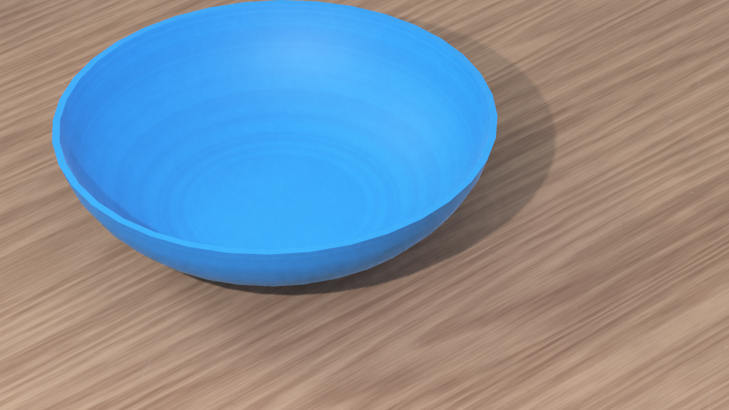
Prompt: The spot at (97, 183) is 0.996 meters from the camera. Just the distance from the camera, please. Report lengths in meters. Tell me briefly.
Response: Based on your figure, 0.996 meters.

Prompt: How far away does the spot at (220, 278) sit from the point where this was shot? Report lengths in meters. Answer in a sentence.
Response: The camera is 0.941 meters from the spot at (220, 278).

